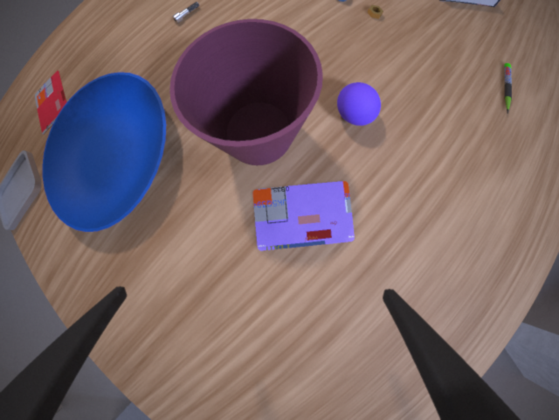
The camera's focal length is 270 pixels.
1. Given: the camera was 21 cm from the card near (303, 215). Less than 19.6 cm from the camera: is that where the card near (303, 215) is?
nope
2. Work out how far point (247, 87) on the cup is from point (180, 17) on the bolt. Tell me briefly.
I get 13.6 cm.
